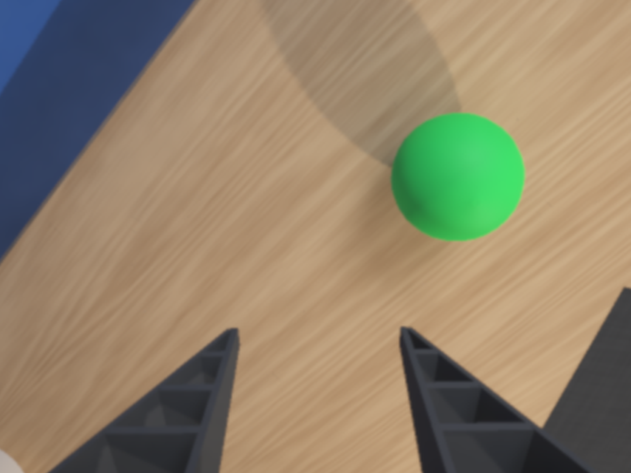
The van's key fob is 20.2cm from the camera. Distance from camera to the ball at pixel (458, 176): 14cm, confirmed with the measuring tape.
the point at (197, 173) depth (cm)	18.4
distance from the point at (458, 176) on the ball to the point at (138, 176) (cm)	12.3
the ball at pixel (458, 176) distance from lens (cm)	14
